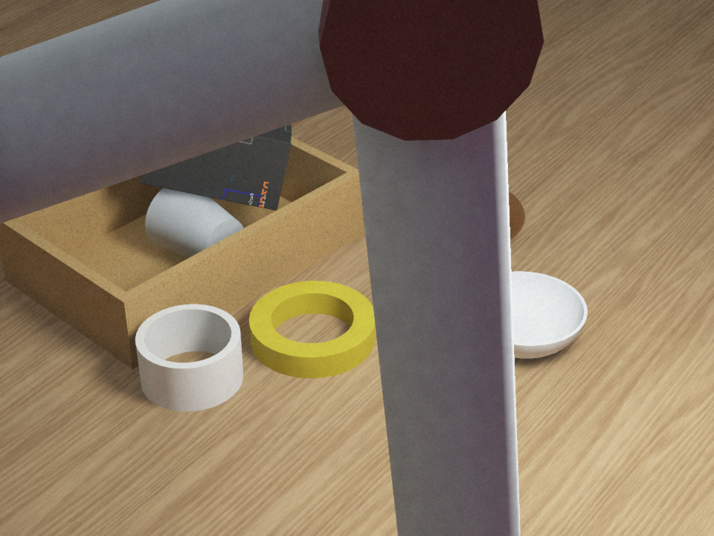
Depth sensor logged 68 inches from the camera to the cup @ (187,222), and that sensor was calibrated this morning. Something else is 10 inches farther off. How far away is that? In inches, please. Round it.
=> 78 inches
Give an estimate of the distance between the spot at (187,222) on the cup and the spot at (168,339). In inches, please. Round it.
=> 7 inches
